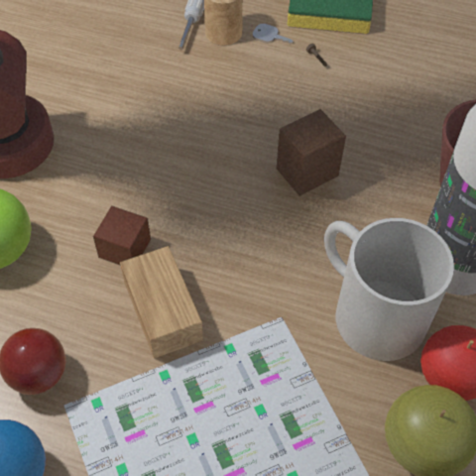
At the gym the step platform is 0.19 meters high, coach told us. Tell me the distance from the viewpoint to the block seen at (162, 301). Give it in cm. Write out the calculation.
Actual span ≈ 4.9 cm
Edge pixels: (136, 311), (188, 291)
Apparent span = √((188 - 136)² + (311 - 291)²) = 56 px
Focal length ≈ 790 px
Depth = focal length · actual span / apparent span = 790 · 4.9 / 56 = 69.1 cm
